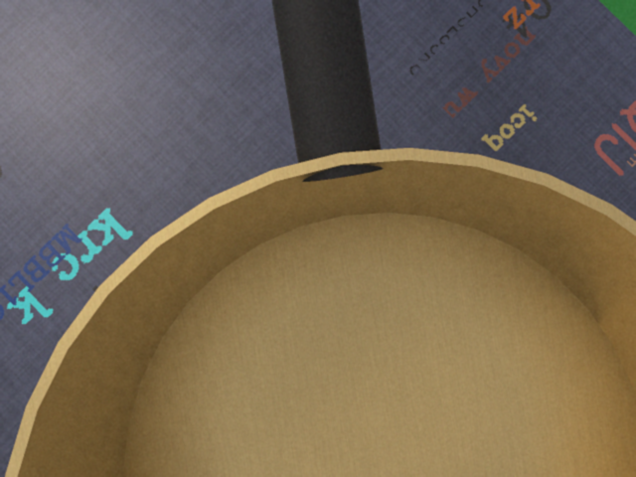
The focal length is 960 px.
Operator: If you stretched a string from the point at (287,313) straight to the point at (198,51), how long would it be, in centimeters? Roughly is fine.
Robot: ~10 cm.
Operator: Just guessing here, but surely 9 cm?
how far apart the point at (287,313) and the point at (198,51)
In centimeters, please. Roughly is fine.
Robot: ~10 cm.
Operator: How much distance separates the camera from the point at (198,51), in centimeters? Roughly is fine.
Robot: ~36 cm.
